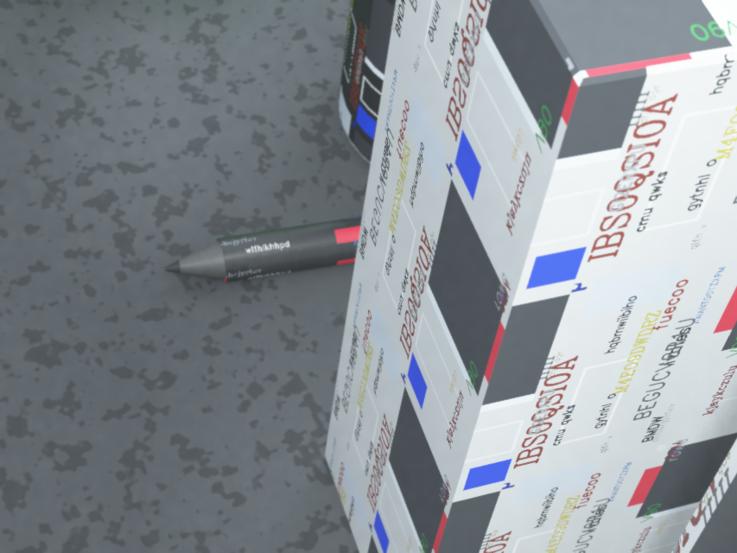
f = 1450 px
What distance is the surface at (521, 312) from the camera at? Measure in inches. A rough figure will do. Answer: 9 inches
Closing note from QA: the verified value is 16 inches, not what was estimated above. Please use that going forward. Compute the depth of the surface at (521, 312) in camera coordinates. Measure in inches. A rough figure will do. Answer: 16 inches
